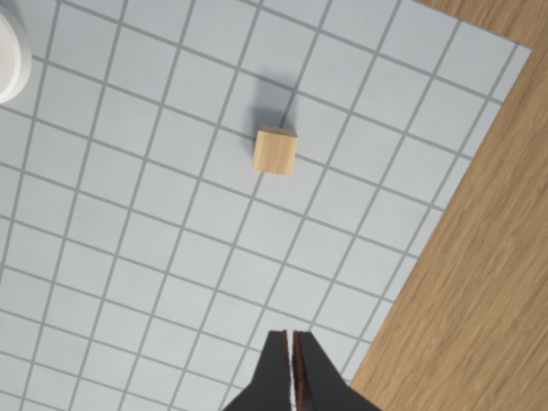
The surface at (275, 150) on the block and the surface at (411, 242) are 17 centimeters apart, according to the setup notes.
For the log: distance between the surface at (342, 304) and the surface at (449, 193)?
15.1 centimeters.
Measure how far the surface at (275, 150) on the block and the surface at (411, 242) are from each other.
17 centimeters.
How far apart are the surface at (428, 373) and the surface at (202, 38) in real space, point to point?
120.1 centimeters.
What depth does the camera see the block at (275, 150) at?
36.6 centimeters.
